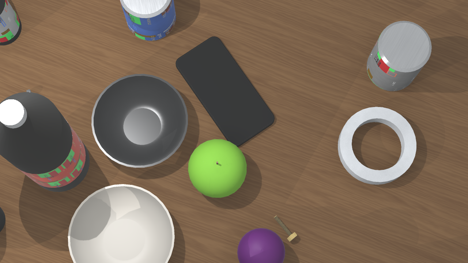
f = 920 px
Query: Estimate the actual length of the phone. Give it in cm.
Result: 16 centimetres
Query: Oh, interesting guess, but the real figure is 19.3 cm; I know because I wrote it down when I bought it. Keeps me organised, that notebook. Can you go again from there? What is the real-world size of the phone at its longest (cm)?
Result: 19.3 centimetres
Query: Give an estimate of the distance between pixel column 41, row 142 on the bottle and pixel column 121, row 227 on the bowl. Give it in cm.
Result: 32.2 centimetres
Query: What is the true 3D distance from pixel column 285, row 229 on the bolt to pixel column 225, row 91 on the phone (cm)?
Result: 26.5 centimetres
